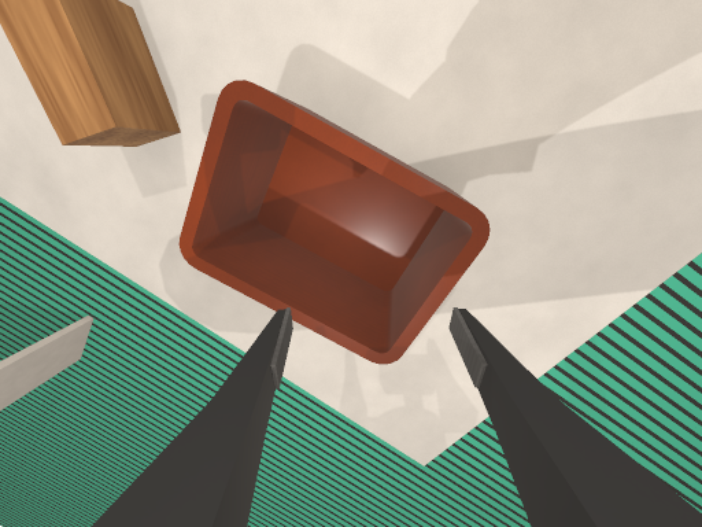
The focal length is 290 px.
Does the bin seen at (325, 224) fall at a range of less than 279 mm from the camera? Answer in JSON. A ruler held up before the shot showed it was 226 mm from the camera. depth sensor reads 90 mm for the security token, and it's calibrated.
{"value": true}

